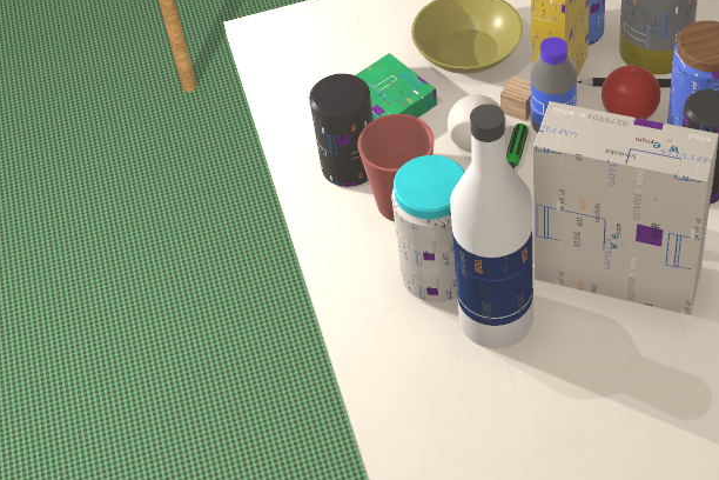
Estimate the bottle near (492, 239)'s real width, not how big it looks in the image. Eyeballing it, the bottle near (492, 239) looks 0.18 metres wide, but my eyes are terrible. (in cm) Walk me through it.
Depth ≈ 124.6 cm
Endpoints: (453, 226), (531, 225)
Apparent size = √((531 - 453)² + (226 - 225)²) = 78 px
Focal length ≈ 1350 px
Real size = depth · apparent size / focal length = 124.6 · 78 / 1350 = 7.2 cm
